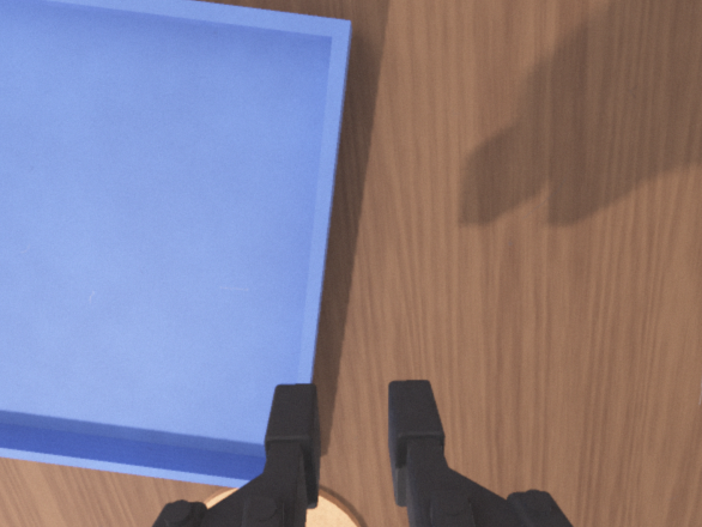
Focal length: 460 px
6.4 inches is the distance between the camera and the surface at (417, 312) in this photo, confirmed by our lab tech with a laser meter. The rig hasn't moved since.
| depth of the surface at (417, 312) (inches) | 6.4 |
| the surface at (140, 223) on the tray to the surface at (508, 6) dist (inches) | 5.1 |
